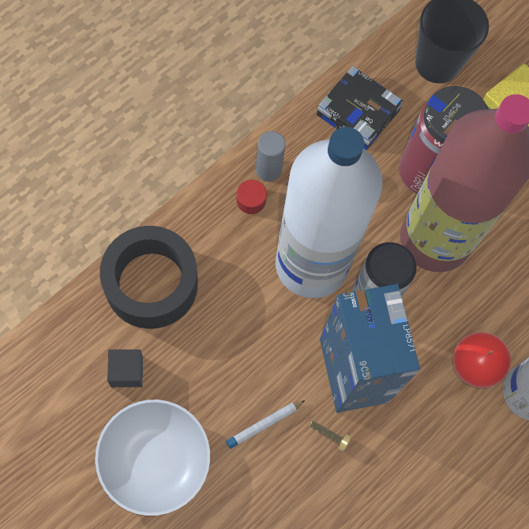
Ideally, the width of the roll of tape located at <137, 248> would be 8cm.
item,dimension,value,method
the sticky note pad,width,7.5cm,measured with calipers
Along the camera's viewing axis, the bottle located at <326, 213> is 83cm out.
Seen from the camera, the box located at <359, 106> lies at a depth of 110cm.
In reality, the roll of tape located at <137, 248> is 11cm wide.
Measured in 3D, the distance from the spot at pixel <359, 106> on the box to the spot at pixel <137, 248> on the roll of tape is 33cm.
